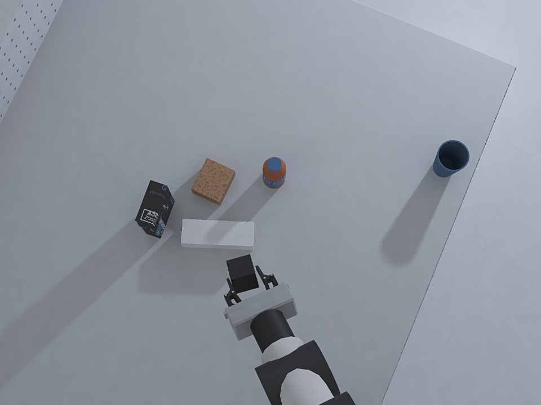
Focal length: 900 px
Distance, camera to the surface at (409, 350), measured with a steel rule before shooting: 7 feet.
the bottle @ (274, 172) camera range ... 5 feet
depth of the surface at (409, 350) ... 7 feet
